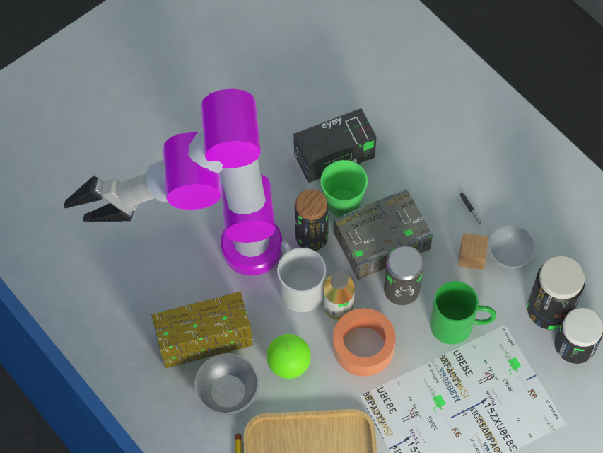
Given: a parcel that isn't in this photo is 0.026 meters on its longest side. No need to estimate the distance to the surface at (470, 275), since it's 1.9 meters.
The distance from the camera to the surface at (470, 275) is 1.9 meters.
